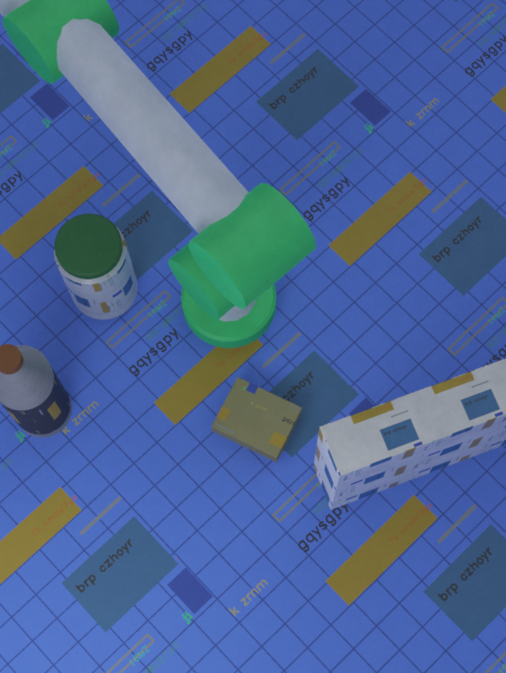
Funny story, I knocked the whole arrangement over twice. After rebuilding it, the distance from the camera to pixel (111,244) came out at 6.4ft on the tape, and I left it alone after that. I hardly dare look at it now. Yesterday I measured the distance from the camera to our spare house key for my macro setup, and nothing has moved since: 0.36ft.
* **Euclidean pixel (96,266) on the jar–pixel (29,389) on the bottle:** 0.7ft
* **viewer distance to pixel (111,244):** 6.4ft
